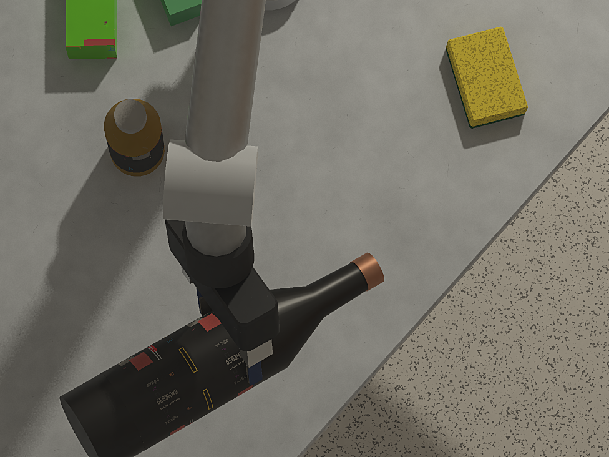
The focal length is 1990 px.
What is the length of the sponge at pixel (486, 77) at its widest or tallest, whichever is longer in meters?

0.09

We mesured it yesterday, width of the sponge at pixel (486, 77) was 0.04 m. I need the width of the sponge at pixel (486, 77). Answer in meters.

0.04

